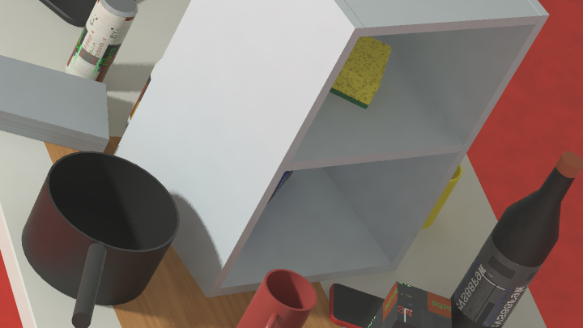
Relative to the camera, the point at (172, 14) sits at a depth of 3.86 metres.
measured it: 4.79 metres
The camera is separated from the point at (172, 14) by 4.79 metres.
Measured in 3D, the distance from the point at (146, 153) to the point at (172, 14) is 0.49 metres.
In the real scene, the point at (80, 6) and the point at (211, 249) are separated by 0.62 metres, point to point.
